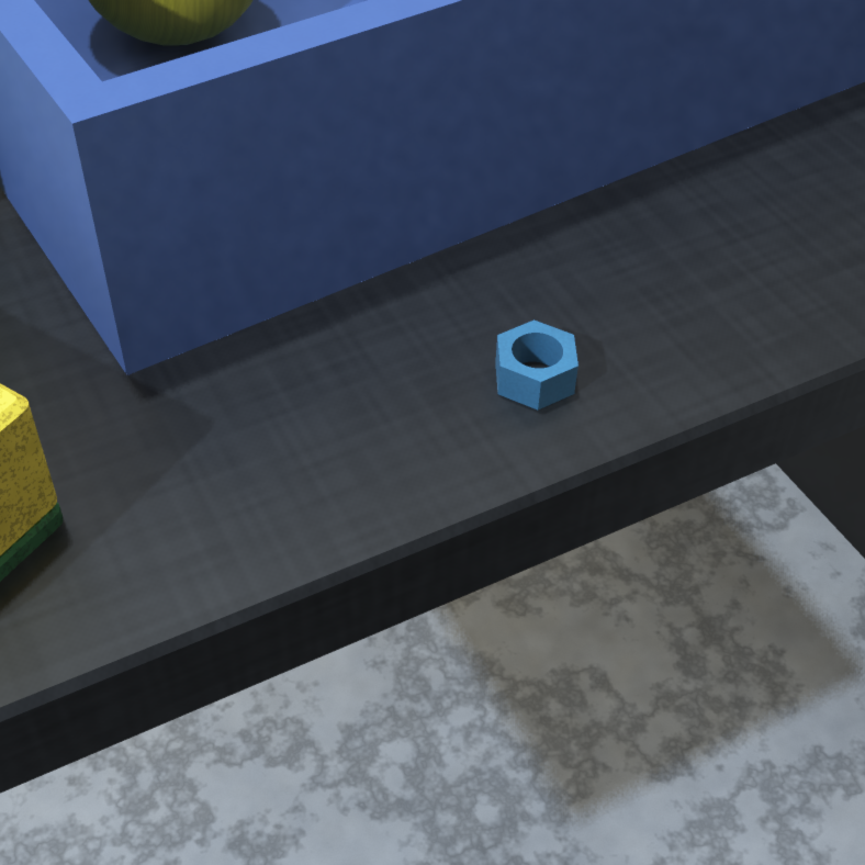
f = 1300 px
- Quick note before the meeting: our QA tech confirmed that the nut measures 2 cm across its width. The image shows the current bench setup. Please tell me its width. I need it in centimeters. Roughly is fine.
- 2 cm
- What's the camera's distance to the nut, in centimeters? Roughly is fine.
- 33 cm
